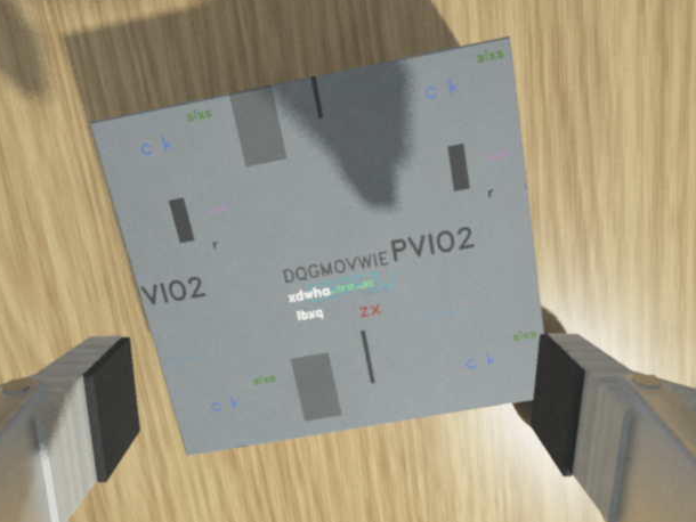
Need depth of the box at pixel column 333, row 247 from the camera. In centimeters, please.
Roughly 18.5 cm.
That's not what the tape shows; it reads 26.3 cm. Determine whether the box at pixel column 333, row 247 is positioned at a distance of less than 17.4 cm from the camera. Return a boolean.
False
